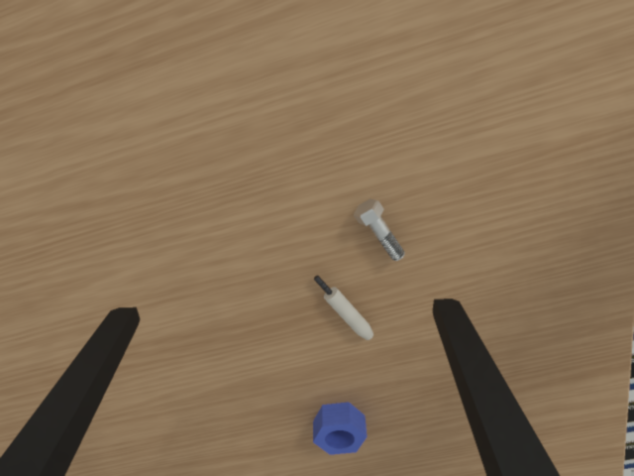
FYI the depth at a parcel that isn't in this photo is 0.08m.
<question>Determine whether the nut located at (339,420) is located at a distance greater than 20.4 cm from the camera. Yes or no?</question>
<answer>Yes.</answer>
